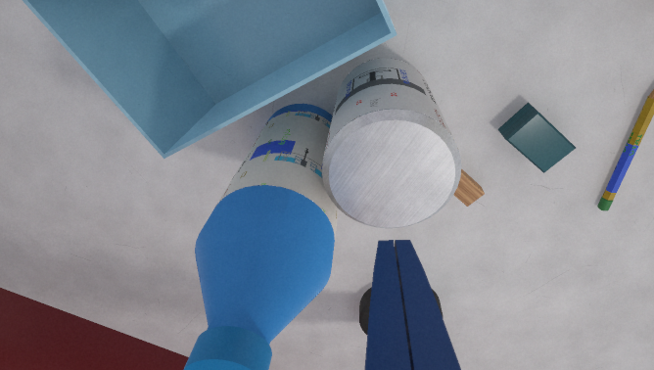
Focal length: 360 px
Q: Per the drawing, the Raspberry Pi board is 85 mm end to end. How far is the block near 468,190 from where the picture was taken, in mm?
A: Around 299 mm
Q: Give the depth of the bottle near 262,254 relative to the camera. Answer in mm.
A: Around 161 mm
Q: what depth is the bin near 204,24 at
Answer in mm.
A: Around 258 mm
